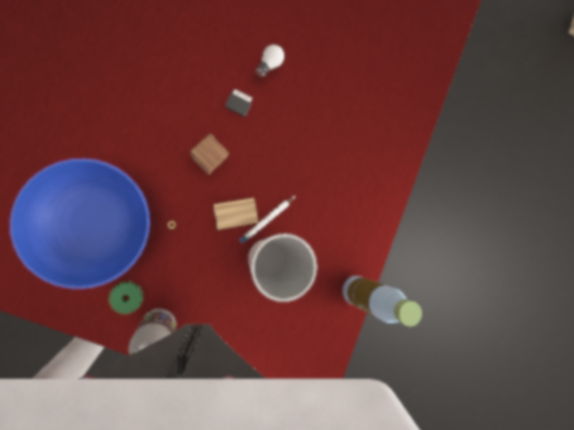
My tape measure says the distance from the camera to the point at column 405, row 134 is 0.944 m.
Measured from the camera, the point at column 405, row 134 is 0.944 m away.
